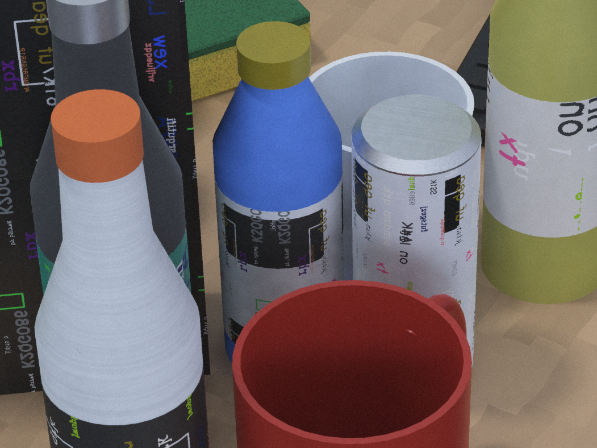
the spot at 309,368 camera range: 85 centimeters.
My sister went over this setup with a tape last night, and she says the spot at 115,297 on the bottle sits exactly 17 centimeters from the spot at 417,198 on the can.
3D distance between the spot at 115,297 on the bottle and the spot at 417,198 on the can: 17 centimeters.
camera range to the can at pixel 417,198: 88 centimeters.
